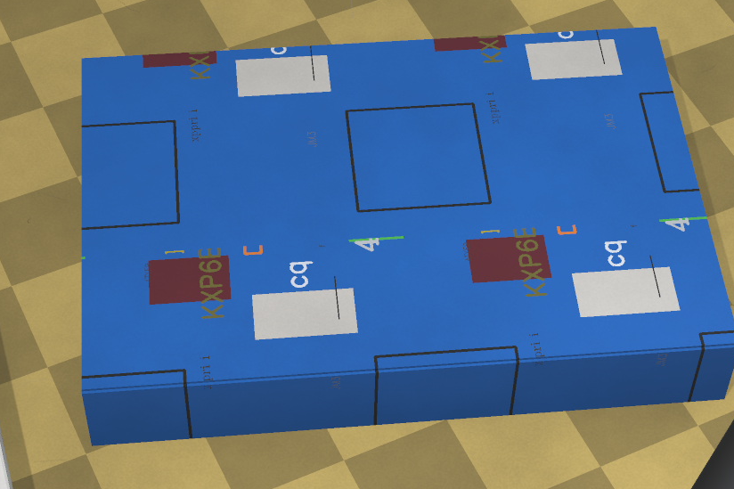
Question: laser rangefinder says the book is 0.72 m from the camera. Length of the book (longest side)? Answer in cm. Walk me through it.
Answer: Distance from the camera = 72.0 cm (as stated)
Opposite edges: (81, 252), (703, 206)
Size in the image = √((703 − 81)² + (252 − 206)²) = 624 px
Focal length ≈ 1840 px
True size = distance from the camera × size in the image / focal length = 72.0 × 624 / 1840 = 24.4 cm
